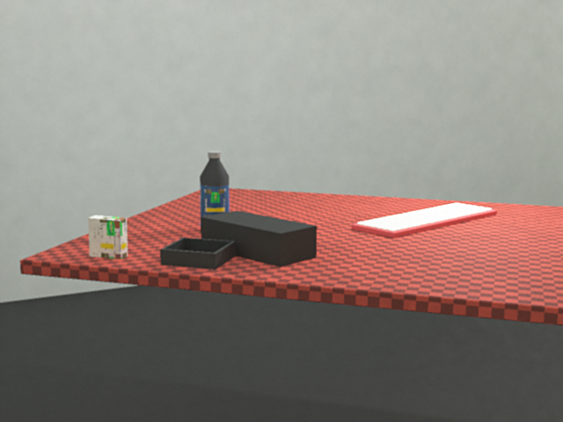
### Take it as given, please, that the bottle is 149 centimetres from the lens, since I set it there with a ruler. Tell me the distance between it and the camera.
149 centimetres

